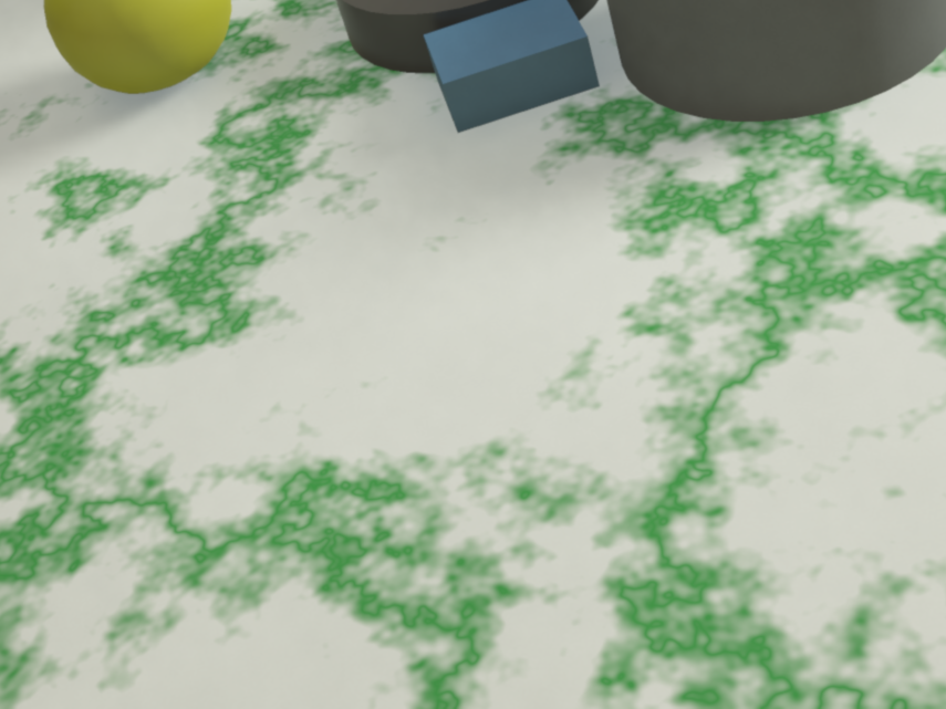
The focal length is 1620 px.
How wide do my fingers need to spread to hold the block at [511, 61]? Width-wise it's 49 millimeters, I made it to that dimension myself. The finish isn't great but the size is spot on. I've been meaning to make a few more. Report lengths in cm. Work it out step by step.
True span ≈ 4.9 cm (your figure)
There's nothing to calculate: the width is 4.9 cm.
